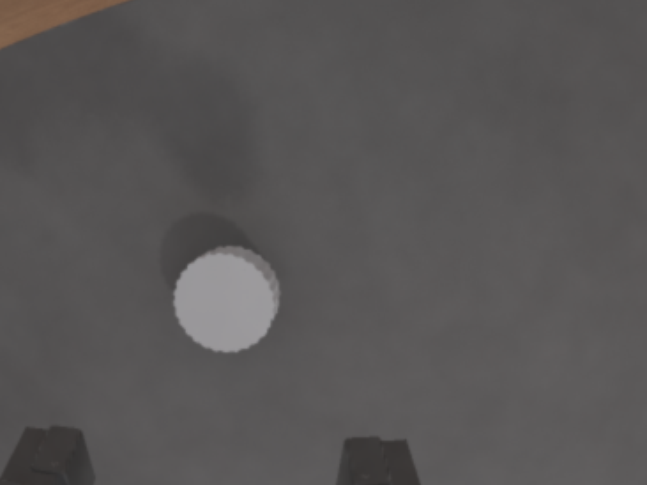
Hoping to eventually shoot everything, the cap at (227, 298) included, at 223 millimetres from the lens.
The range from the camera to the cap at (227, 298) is 179 millimetres.
